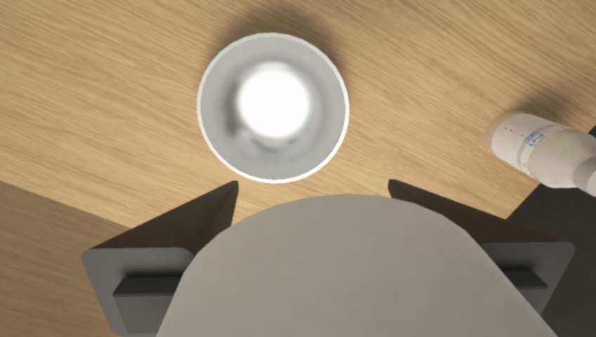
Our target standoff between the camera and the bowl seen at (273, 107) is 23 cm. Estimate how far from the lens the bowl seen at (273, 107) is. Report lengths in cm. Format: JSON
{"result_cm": 31}
